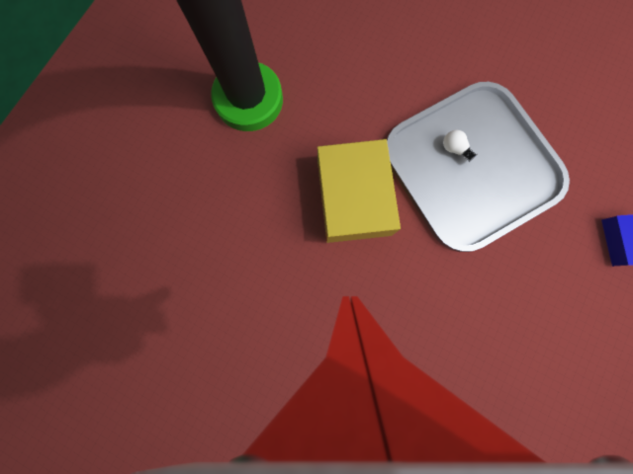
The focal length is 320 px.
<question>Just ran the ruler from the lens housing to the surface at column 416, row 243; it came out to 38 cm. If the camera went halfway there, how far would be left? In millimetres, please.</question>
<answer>190</answer>
